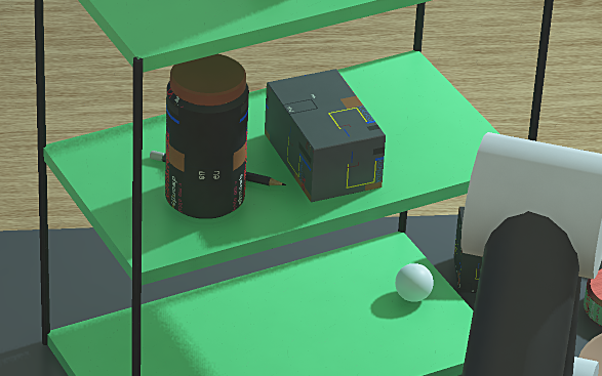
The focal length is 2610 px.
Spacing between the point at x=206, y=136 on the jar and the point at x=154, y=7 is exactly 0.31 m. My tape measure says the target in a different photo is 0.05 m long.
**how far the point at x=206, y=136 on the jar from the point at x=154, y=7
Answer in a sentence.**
The answer is 0.31 m.

